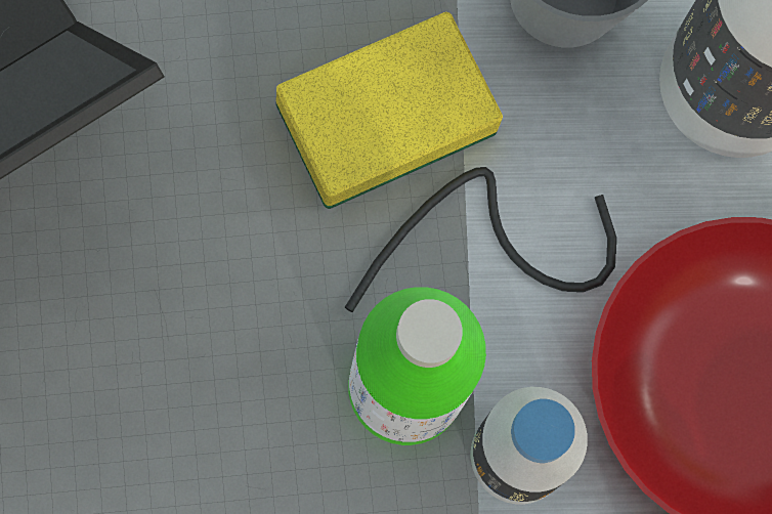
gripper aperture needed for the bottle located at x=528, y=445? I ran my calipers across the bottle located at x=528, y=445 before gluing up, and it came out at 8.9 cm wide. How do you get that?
Physical size = 8.9 cm, as given
There's nothing to calculate: the width is 8.9 cm.
